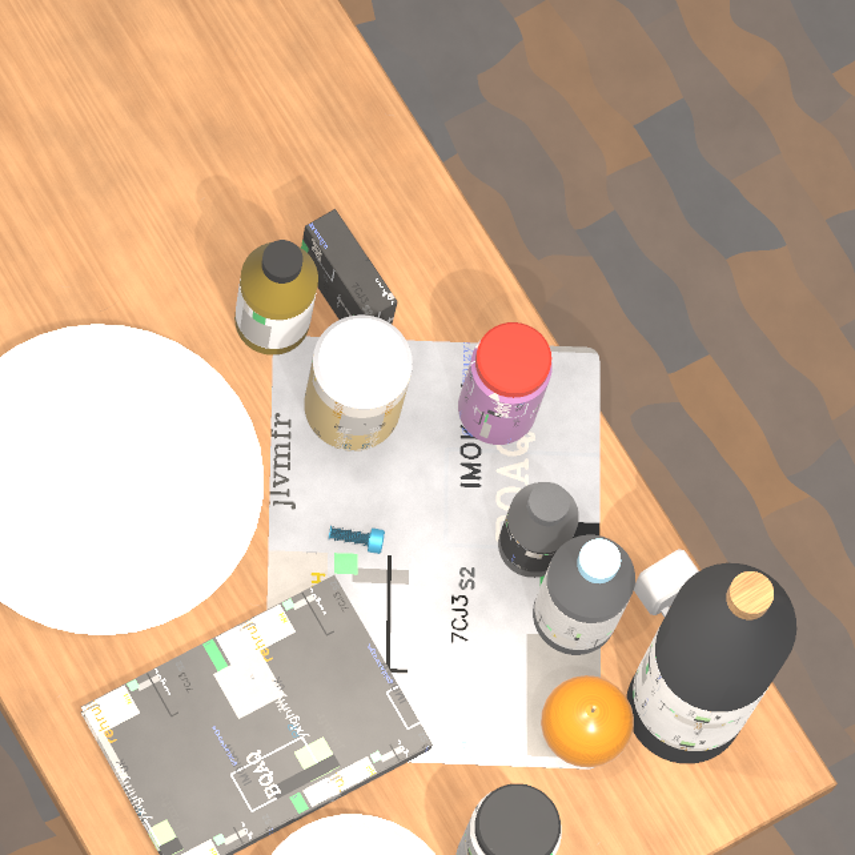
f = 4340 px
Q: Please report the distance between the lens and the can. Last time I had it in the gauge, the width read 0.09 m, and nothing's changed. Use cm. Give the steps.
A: Physical span = 9.0 cm (as stated)
Edges: (309, 373), (406, 392)
Span in pixels = √((406 − 309)² + (392 − 373)²) = 99 px
Distance from the camera = focal length × physical span / span in pixels = 4340 × 9.0 / 99 = 394.5 cm
